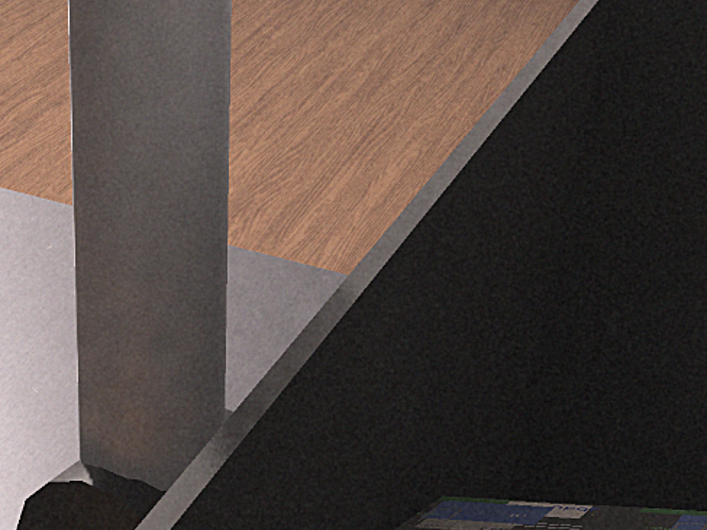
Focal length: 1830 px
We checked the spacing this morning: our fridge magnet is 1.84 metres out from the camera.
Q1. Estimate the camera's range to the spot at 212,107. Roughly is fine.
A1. Roughly 0.47 metres.

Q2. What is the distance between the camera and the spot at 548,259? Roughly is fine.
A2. Approximately 0.66 metres.

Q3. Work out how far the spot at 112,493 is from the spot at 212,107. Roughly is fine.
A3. Close to 0.11 metres.

